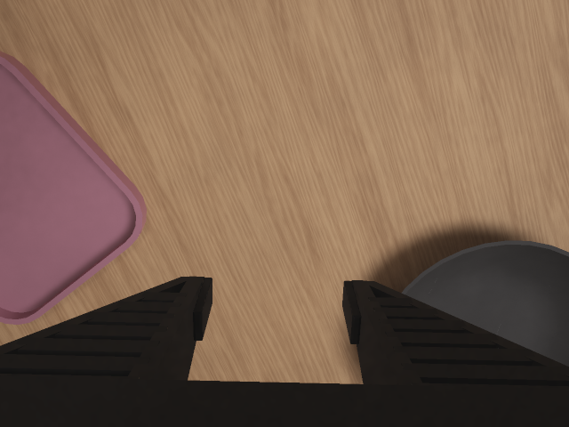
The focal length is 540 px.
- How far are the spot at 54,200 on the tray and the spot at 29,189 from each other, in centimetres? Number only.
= 1.8
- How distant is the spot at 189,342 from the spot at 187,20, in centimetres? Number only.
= 29.2
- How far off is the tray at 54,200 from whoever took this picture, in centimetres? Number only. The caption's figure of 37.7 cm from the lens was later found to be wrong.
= 38.5
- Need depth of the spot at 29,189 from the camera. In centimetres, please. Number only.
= 38.2
